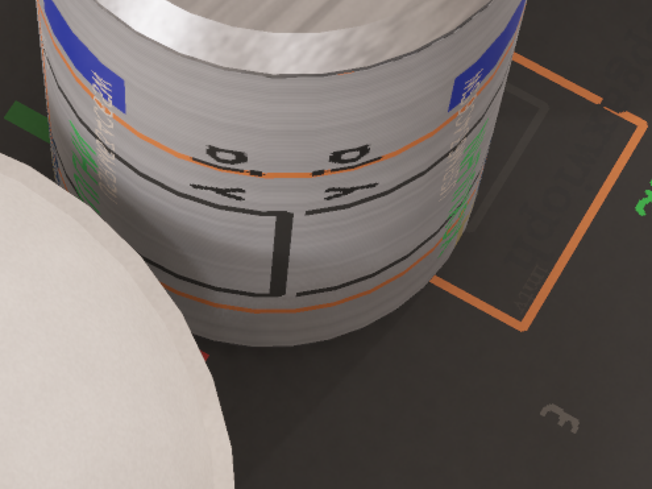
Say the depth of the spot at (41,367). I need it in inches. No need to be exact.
17 in
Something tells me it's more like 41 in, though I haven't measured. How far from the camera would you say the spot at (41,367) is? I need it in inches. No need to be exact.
17 in
